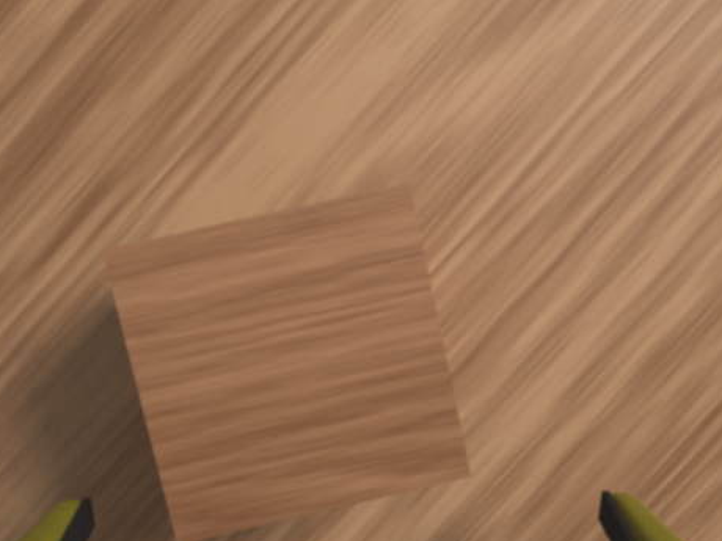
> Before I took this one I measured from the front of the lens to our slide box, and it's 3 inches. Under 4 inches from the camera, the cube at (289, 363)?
Yes
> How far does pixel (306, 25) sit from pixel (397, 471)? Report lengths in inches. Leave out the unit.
3
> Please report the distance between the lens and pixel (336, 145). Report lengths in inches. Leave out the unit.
5
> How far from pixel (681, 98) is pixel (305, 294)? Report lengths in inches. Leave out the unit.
3
